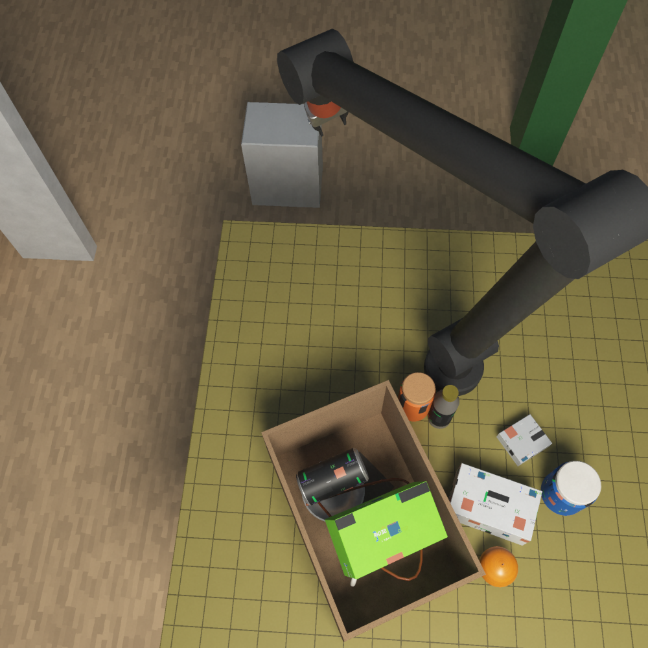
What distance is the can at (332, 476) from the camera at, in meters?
approx. 1.222 m
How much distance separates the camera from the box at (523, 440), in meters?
approx. 1.381 m
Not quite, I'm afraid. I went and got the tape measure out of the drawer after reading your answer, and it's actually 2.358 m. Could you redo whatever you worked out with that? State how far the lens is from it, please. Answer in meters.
2.358 m
